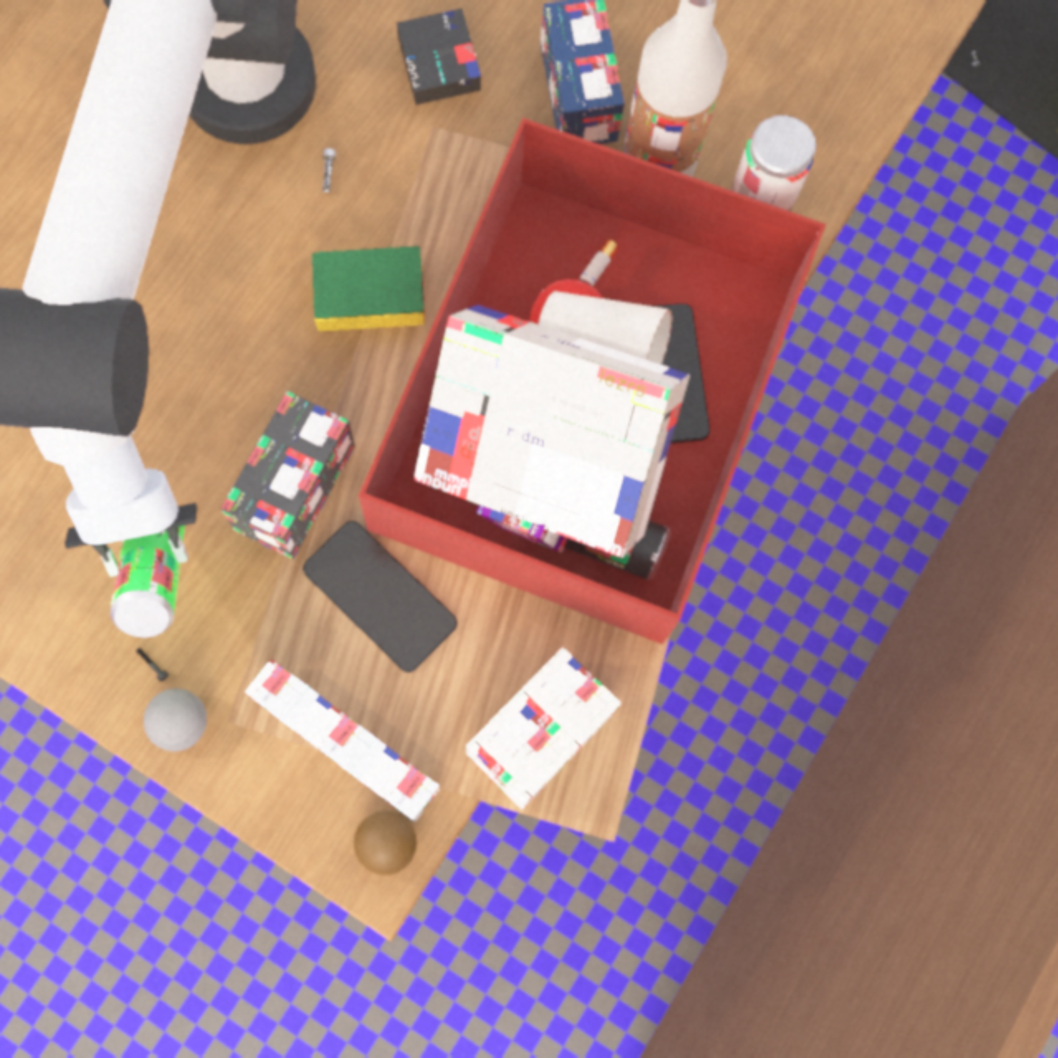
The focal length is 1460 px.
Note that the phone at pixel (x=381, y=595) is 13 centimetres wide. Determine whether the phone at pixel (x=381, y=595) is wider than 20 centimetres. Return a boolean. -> false
